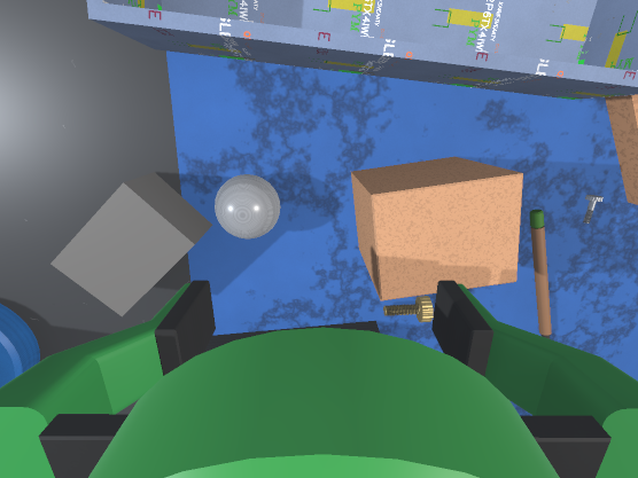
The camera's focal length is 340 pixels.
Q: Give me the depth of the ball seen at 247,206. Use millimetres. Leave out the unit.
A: 195
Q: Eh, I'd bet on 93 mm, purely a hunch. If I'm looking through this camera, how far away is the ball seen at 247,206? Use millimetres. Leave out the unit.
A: 195
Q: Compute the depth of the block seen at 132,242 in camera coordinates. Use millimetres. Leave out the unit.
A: 198
